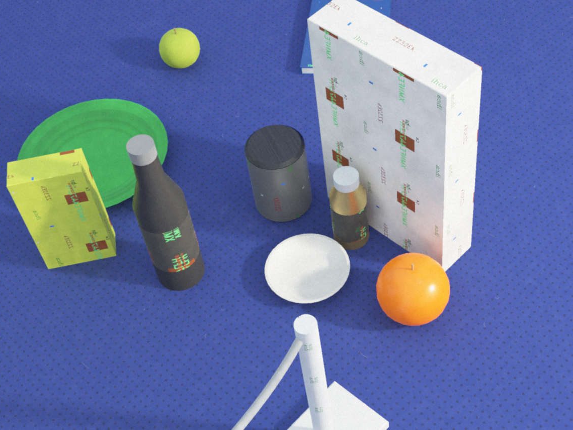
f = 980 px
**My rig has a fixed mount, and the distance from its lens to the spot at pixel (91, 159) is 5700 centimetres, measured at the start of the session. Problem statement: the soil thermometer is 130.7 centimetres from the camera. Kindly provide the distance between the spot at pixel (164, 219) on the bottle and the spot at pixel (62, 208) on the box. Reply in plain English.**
About 14.6 centimetres.

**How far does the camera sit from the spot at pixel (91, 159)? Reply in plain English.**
I think there's been a mix-up: it looks like 135.4 centimetres, not 5700 centimetres.

